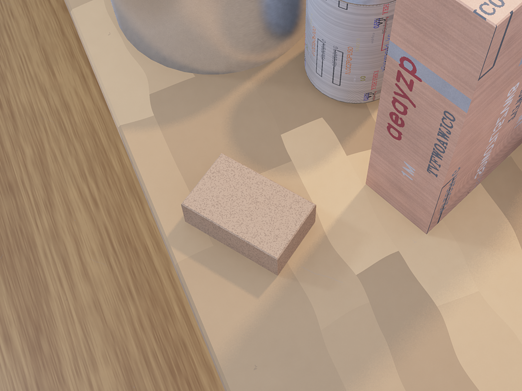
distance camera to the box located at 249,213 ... 511 millimetres
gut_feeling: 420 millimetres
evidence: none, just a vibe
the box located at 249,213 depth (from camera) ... 511 millimetres
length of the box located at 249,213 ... 77 millimetres
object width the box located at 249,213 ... 51 millimetres
